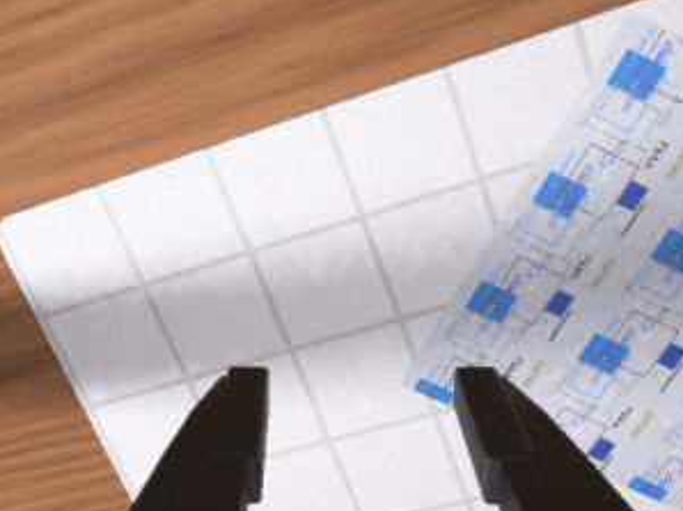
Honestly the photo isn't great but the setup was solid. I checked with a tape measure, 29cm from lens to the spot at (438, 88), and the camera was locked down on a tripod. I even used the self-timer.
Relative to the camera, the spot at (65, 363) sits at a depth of 35cm.
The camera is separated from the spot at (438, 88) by 29cm.
